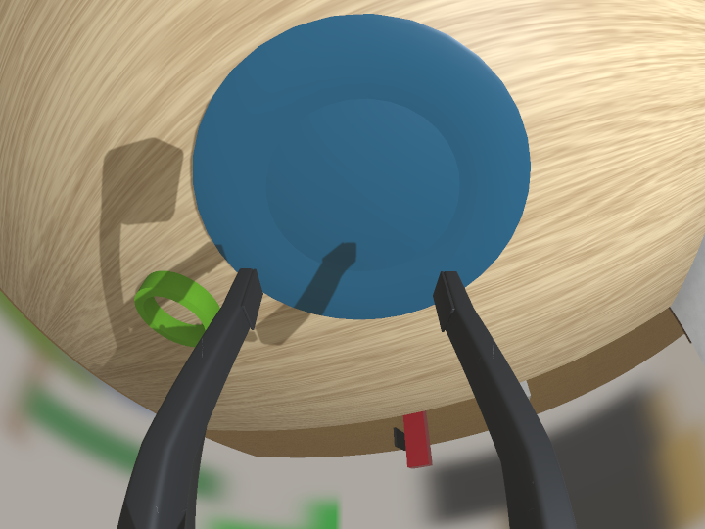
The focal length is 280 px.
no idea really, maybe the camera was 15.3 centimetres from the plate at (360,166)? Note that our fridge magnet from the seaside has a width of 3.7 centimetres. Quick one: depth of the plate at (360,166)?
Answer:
Around 17.4 centimetres.
